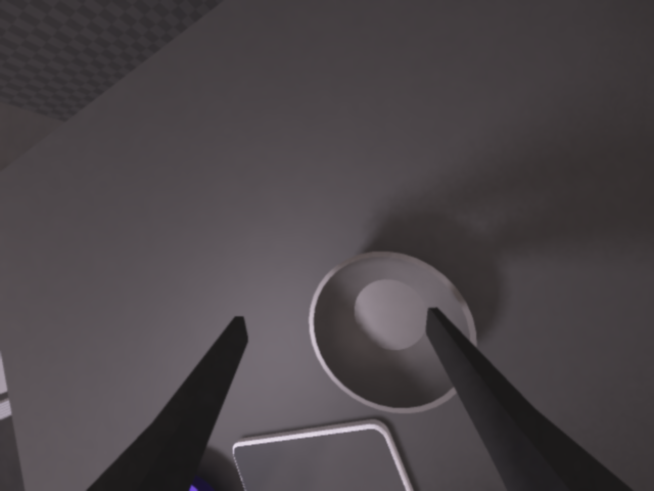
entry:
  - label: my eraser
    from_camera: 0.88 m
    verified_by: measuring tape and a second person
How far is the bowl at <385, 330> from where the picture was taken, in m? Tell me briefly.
The depth is 0.177 metres.
